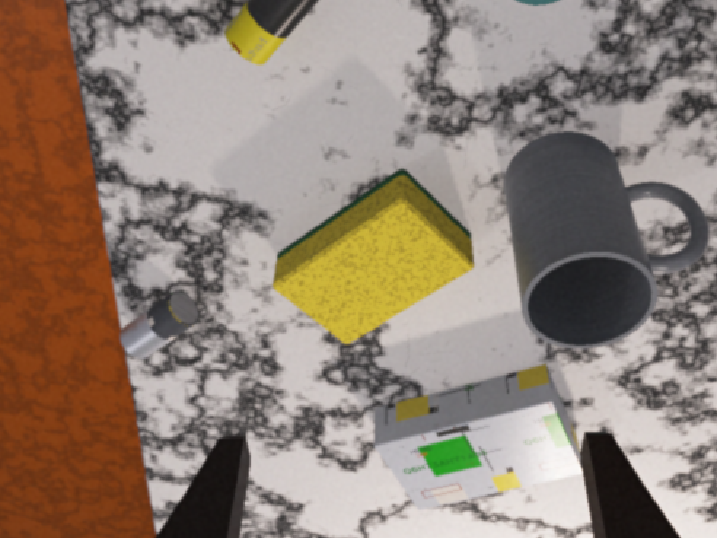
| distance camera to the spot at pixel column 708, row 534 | 0.779m |
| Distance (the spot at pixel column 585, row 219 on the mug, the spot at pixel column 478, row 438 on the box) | 0.249m |
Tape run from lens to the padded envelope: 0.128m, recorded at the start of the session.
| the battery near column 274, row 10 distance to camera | 0.429m |
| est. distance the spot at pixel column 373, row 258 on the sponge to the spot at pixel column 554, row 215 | 0.123m |
